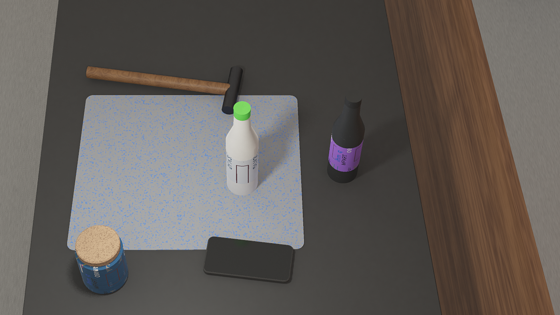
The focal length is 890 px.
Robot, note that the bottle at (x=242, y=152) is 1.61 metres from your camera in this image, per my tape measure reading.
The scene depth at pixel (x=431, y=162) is 2.11 metres.
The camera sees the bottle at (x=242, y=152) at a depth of 1.61 metres.
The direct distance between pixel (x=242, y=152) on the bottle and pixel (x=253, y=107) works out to 0.26 metres.
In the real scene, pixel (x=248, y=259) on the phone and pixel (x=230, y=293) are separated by 0.07 metres, point to point.
